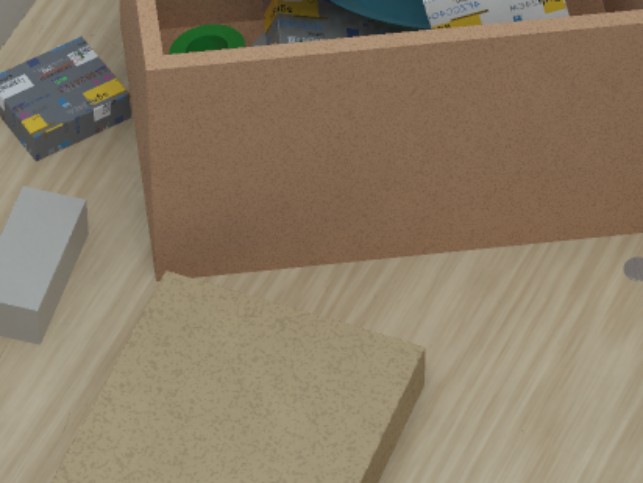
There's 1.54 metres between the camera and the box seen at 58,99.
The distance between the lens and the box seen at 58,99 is 1.54 metres.
